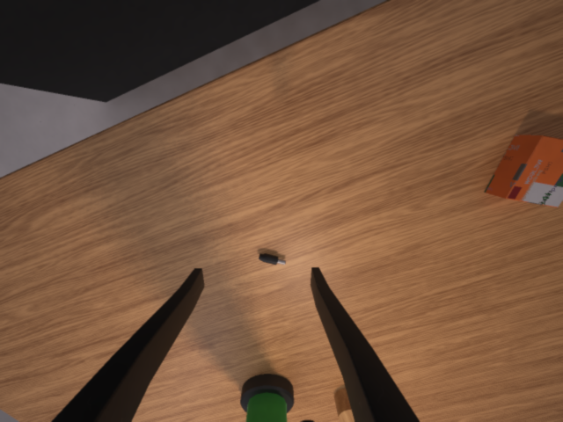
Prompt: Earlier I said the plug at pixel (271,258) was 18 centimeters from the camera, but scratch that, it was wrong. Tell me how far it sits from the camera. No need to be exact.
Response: 25 centimeters

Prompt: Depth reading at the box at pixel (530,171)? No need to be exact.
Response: 20 centimeters

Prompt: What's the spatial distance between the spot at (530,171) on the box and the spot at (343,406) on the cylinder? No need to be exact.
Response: 41 centimeters

